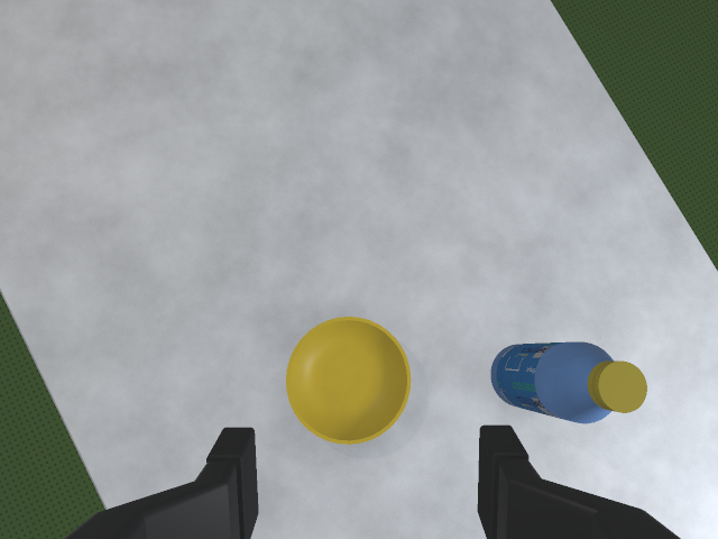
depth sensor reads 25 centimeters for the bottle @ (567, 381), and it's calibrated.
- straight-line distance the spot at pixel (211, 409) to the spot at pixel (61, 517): 69.6 centimeters
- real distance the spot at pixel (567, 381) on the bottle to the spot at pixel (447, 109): 19.7 centimeters
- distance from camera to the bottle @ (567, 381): 25 centimeters
